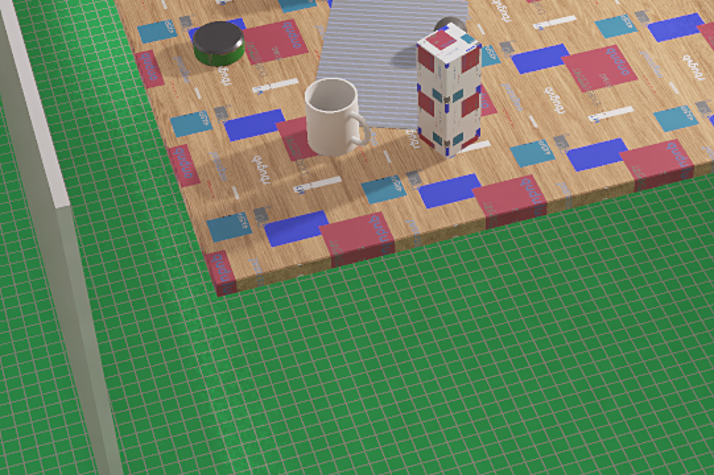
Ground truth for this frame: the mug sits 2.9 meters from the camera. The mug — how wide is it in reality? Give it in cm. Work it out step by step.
Depth = 290.0 cm (from the question)
Opposite edges: (306, 125), (356, 108)
Apparent size = sqrt((356 - 306)**2 + (125 - 108)**2) = 53 px
Focal length ~ 1880 px
Physical size = depth * apparent size / focal length = 290.0 * 53 / 1880 = 8.2 cm
